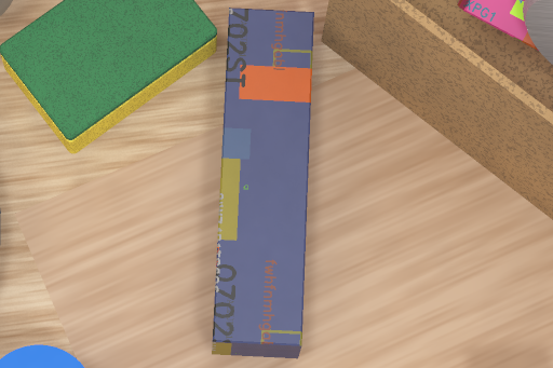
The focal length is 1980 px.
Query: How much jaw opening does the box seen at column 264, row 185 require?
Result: 1.7 inches.
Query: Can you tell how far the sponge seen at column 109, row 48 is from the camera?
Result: 39.9 inches.
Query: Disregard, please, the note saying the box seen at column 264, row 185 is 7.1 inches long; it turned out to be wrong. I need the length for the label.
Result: 6.9 inches.
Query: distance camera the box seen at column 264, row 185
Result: 38.9 inches.
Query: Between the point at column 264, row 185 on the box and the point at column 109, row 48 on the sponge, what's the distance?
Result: 4.3 inches.
